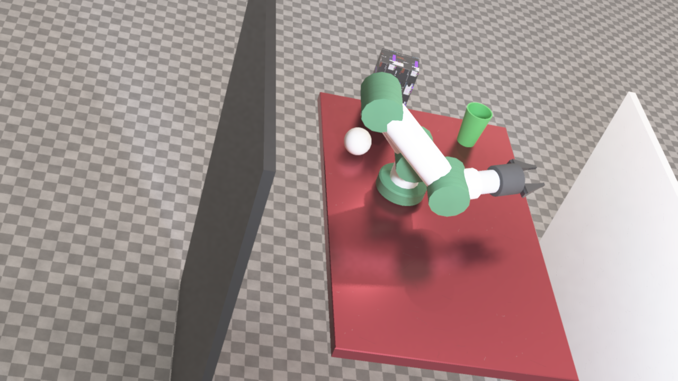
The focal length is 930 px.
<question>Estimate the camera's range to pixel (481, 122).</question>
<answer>Approximately 8 ft</answer>
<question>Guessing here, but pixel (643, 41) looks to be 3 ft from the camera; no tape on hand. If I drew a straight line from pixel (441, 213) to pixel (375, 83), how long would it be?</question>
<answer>Approximately 1 ft</answer>
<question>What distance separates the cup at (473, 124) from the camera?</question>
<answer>Approximately 8 ft</answer>
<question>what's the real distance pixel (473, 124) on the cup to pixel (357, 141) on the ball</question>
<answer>Approximately 1 ft</answer>
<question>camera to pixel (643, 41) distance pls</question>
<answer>Approximately 16 ft</answer>
